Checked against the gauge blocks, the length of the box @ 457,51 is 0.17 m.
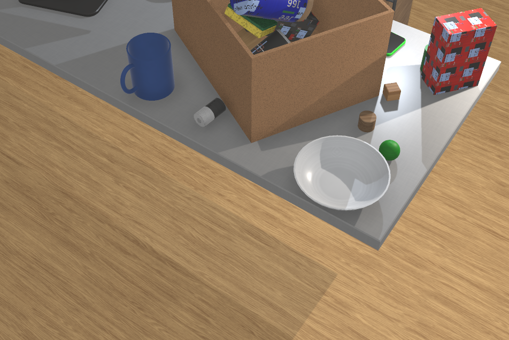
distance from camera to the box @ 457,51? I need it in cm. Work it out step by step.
Physical span: about 17.0 cm (given)
Edge pixels: (448, 92), (468, 11)
Span in the image = sqrt((468 - 448)^2 + (92 - 11)^2) = 83 px
Focal length: about 690 px
Depth = focal length * physical span / span in the image = 690 * 17.0 / 83 = 141.3 cm
